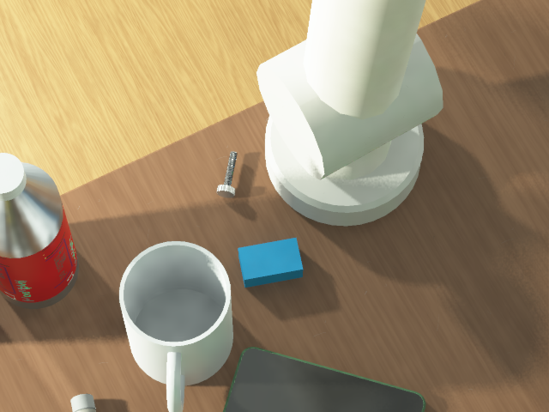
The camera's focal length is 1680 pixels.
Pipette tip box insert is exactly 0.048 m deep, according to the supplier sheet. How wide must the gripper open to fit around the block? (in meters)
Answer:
0.03
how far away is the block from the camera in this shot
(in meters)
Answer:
1.29
